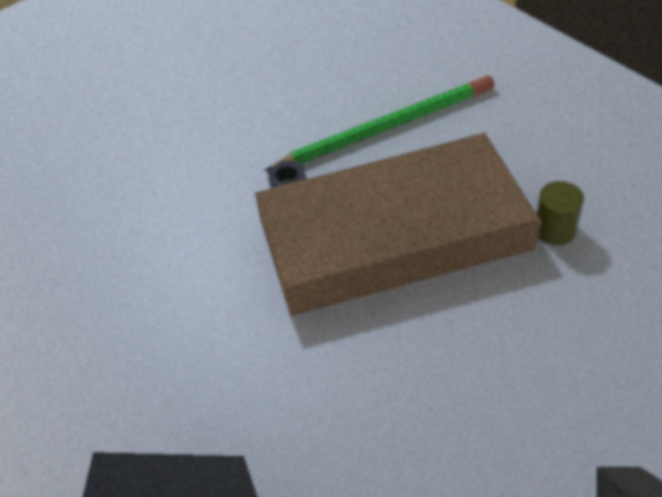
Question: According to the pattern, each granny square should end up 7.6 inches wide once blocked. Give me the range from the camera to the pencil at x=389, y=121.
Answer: 18 inches

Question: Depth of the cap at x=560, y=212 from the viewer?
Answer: 15.2 inches

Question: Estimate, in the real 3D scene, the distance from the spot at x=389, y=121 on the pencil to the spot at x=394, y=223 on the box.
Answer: 3.5 inches

